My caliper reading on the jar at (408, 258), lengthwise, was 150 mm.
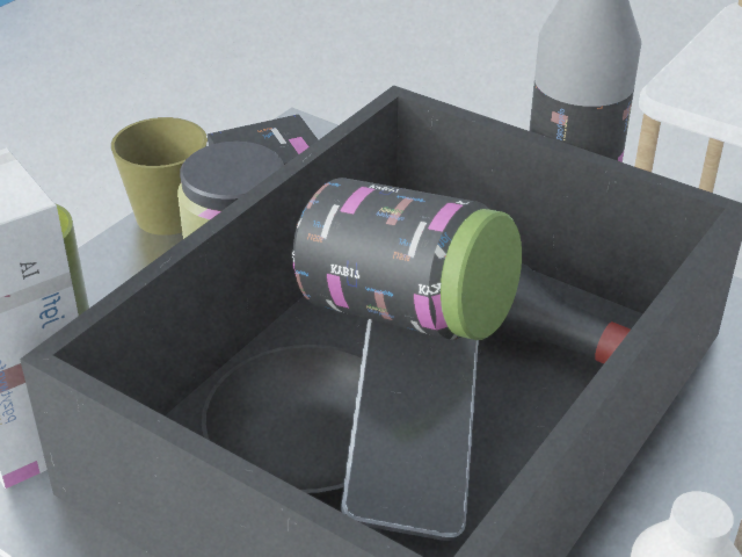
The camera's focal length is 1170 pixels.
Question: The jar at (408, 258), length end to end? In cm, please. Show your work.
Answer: Physical size ≈ 15.0 cm (given)
So the length is 15.0 cm.
